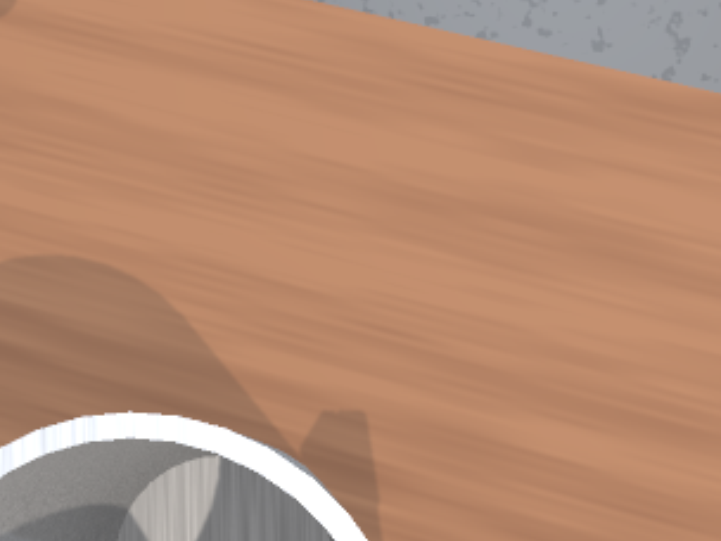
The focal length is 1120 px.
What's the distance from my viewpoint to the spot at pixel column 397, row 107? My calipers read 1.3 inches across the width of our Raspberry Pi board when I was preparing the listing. 8 inches
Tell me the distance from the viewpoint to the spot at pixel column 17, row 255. 8 inches
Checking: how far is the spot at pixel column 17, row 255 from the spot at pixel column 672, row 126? 5 inches
